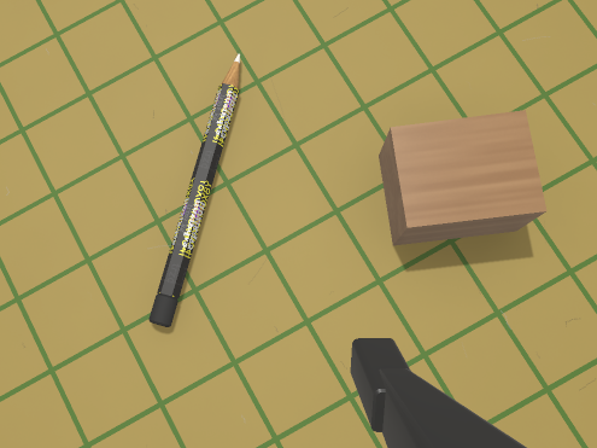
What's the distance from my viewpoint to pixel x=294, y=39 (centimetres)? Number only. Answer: 35.9
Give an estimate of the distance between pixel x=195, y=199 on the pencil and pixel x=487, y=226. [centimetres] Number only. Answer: 13.4
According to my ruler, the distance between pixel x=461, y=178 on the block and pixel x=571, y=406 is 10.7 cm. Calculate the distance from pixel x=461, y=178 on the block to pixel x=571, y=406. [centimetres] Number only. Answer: 10.7
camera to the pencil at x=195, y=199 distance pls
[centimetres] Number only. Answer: 30.5
